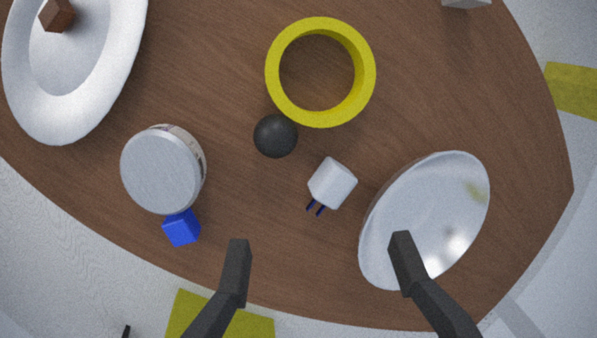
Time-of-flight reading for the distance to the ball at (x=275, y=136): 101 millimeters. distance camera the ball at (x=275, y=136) 101 millimeters
